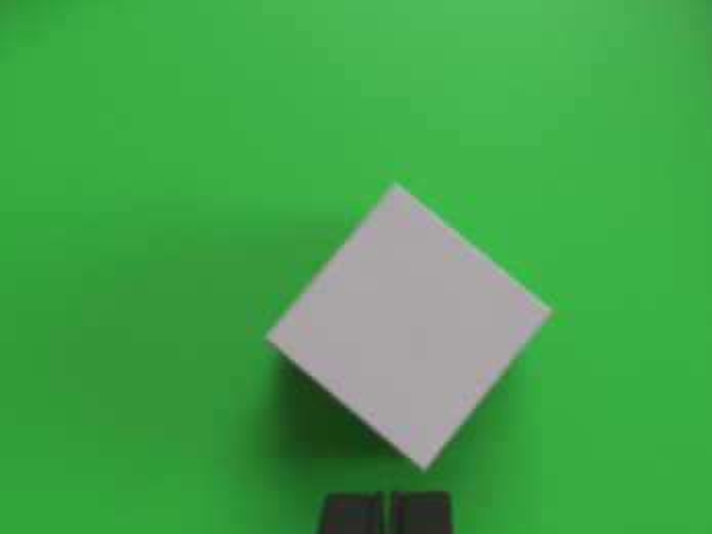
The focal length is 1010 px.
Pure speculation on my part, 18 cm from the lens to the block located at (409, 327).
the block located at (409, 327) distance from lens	19.9 cm.
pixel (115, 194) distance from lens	24.4 cm.
